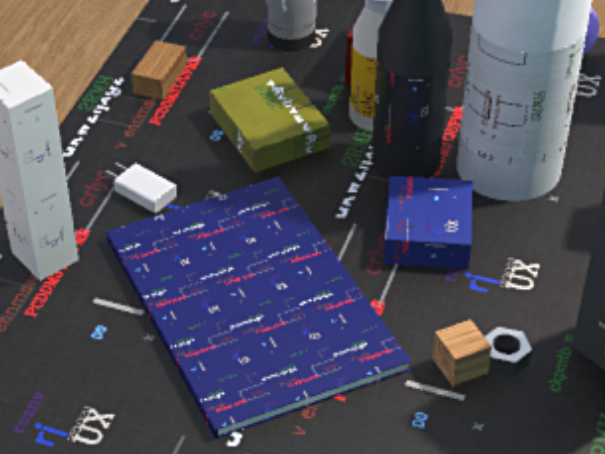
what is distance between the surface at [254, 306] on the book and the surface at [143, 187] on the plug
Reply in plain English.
It comes to 17.1 centimetres.
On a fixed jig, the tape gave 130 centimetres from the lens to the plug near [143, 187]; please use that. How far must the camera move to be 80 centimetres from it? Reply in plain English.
It works out to 50 centimetres.
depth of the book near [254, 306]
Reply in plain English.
119.5 centimetres.
